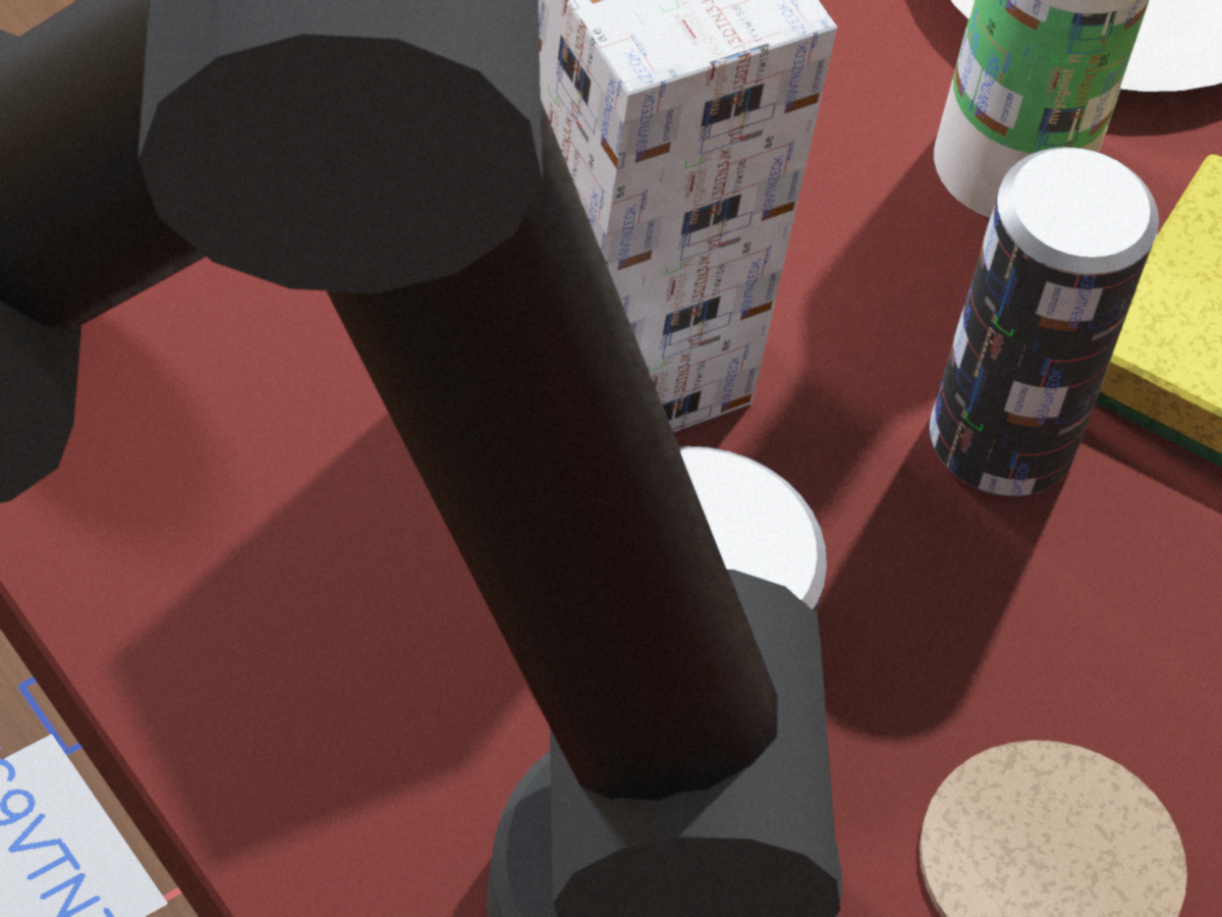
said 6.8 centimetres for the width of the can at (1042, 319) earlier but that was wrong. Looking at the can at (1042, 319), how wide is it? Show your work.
Depth ≈ 112.0 cm
Edge pixels: (966, 297), (1115, 347)
Apparent size = √((1115 − 966)² + (347 − 297)²) = 157 px
Focal length ≈ 3350 px
True size = depth × apparent size ÷ focal length = 112.0 × 157 ÷ 3350 = 5.2 cm
